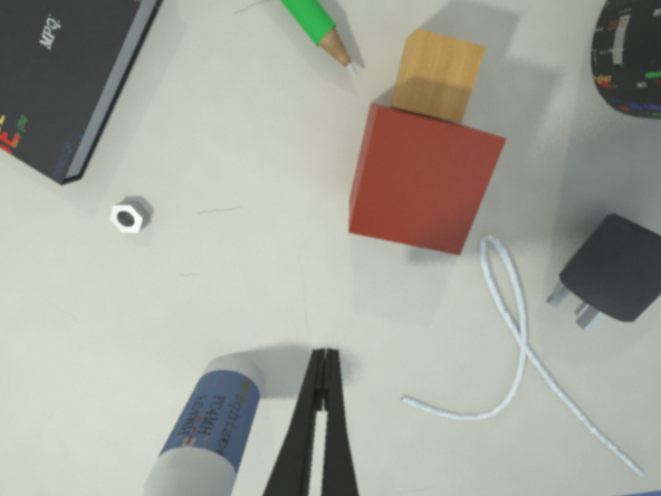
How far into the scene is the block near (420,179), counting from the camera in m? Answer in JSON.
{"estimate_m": 0.139}
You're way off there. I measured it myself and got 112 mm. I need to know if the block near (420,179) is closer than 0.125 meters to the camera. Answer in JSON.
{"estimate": true}
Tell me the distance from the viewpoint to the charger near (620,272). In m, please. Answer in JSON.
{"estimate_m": 0.133}
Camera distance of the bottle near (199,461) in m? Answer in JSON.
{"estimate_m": 0.146}
